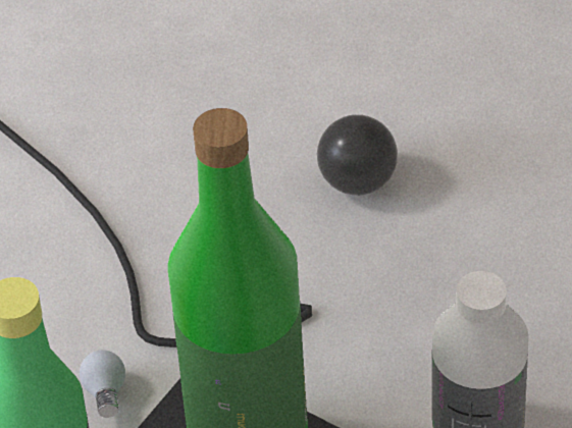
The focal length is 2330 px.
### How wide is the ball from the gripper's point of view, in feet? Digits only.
0.2

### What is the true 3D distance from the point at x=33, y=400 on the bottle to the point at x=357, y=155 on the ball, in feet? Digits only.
1.2

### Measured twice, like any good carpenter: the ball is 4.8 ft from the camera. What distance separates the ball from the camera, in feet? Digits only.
4.8

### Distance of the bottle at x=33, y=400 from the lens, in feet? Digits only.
4

